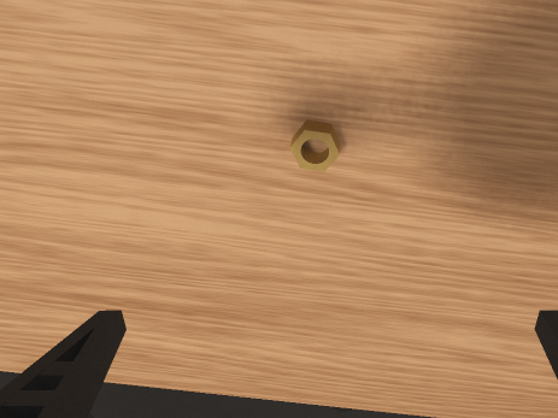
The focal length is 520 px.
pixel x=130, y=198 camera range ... 9 inches
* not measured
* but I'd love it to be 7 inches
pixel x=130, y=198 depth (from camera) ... 9 inches
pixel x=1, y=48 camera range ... 8 inches
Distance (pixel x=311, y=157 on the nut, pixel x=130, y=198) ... 3 inches
